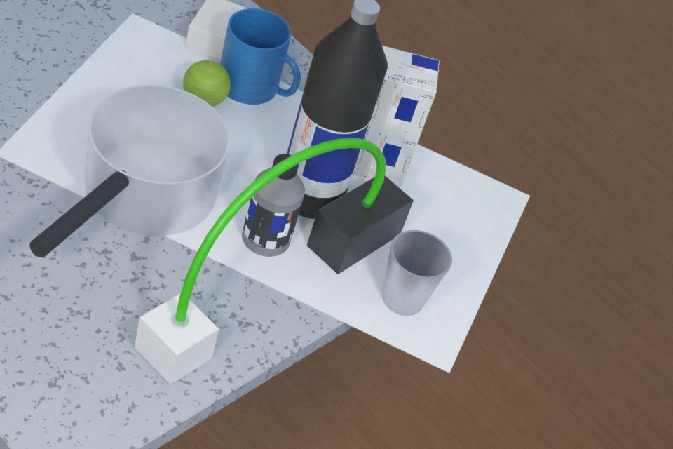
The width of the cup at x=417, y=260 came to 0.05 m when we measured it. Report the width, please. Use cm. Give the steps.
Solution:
Actual size = 5.0 cm, as given
Answer: 5.0 cm
